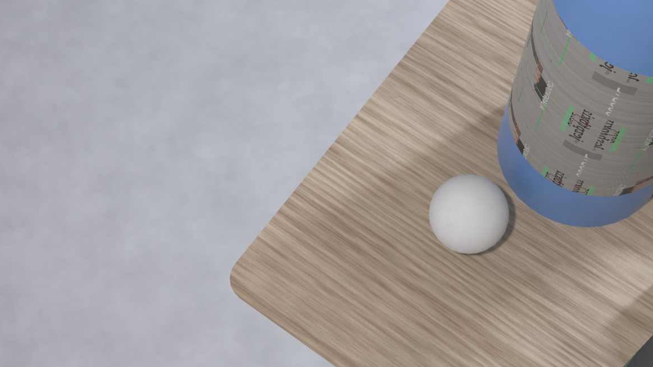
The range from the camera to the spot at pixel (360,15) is 65.3 inches.
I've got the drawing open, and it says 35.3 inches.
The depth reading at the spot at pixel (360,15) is 35.3 inches.
